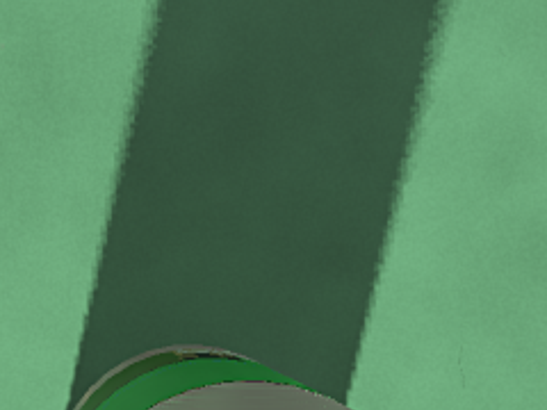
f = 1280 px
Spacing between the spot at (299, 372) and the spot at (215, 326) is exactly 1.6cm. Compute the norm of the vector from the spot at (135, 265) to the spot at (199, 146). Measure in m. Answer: About 0.022 m.
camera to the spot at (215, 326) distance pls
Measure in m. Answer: About 0.212 m.
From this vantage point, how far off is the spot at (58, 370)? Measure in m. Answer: About 0.207 m.
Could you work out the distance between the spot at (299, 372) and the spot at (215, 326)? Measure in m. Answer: 0.016 m.
